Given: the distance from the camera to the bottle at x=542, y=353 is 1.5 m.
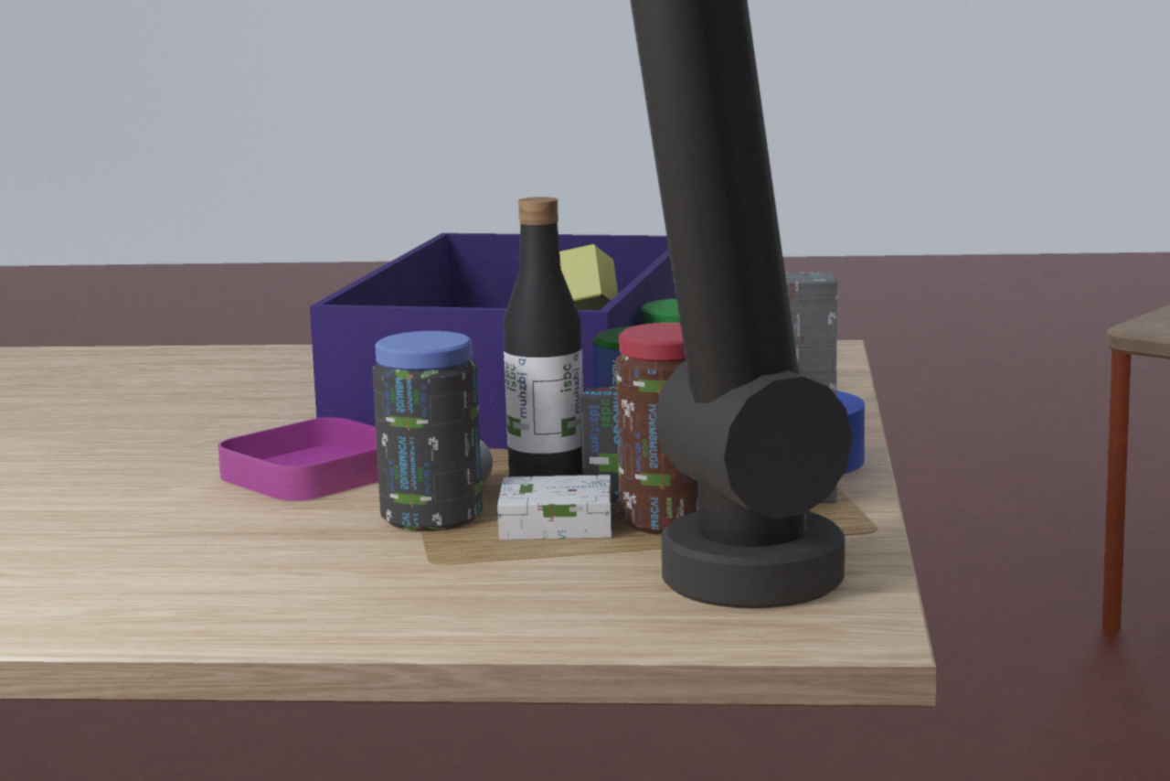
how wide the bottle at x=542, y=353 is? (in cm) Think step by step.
Distance ≈ 150.0 cm (as stated)
Opposite edges: (504, 337), (581, 335)
Size in pixels = √((581 − 504)² + (337 − 335)²) = 77 px
Focal length ≈ 2030 px
Actual size = distance × size in pixels ÷ focal length = 150.0 × 77 ÷ 2030 = 5.7 cm
